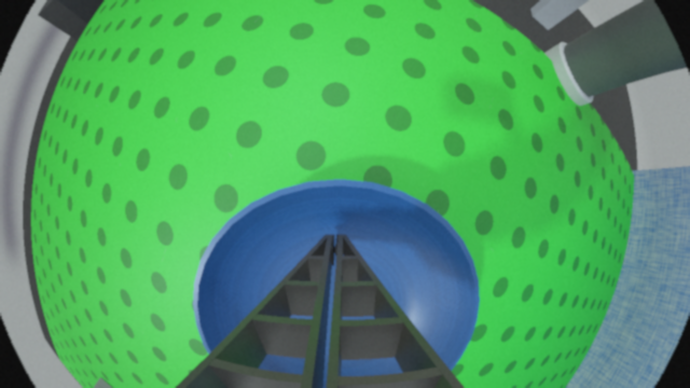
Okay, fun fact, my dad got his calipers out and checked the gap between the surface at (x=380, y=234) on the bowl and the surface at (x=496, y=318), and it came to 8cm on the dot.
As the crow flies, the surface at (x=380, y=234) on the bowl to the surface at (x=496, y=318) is 8cm.
